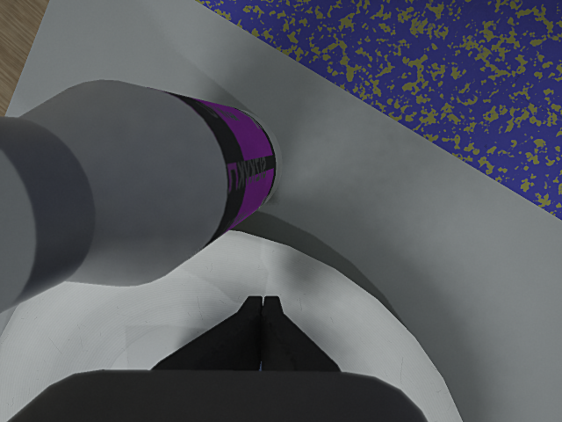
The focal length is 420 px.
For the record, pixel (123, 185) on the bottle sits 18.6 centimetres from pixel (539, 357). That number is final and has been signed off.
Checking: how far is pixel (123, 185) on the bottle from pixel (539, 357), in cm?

18.6

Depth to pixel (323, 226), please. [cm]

18.5

